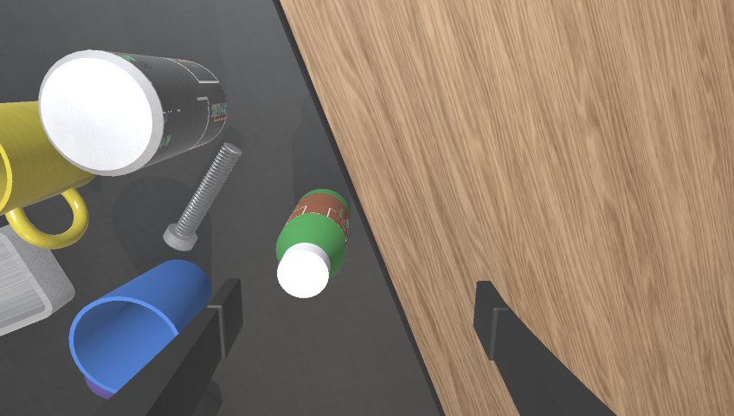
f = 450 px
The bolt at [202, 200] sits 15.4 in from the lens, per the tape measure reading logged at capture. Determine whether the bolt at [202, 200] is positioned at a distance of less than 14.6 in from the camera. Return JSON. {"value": false}
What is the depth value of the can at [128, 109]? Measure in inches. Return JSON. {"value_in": 10.2}
